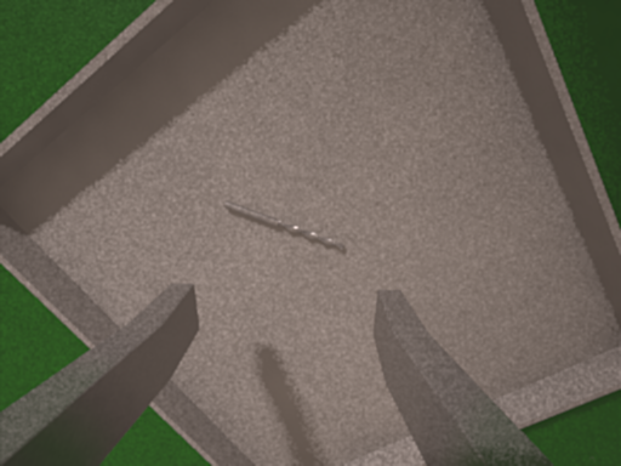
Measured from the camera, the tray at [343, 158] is 13.1 cm away.
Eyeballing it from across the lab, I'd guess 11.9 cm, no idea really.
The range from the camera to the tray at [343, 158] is 13.1 cm.
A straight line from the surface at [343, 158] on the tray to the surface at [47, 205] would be 13.9 cm long.
